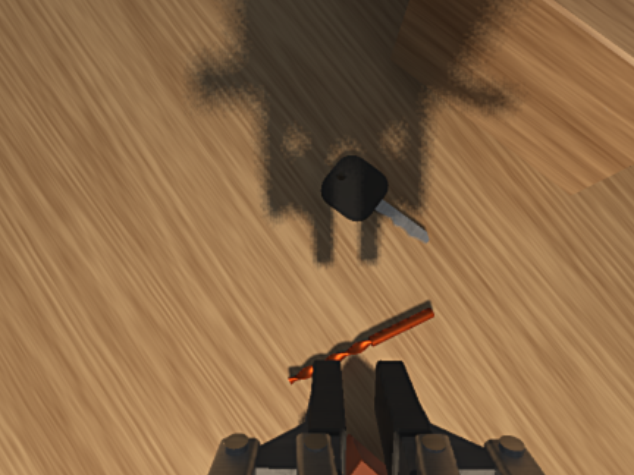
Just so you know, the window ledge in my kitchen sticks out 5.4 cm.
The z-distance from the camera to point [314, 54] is 19.5 cm.
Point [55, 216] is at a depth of 17.1 cm.
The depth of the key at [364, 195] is 17.5 cm.
